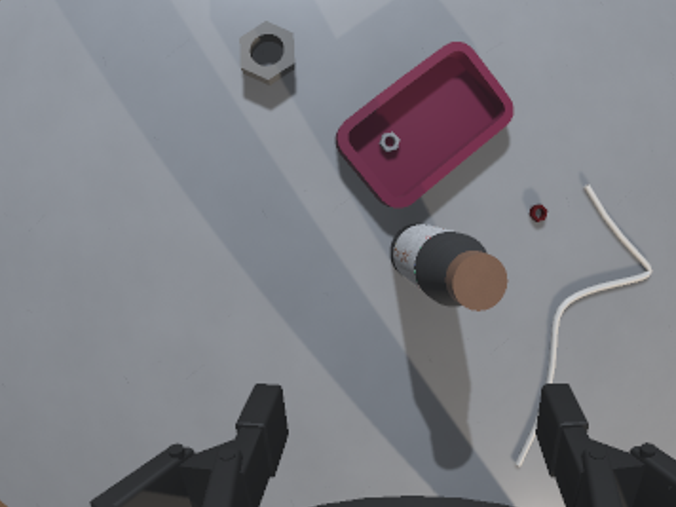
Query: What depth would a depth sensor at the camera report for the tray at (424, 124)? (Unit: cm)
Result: 38cm
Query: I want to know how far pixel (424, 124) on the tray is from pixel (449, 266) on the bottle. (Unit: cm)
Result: 15cm
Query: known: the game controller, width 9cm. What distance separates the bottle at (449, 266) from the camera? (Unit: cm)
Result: 27cm
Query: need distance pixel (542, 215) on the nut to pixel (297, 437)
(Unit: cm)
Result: 27cm
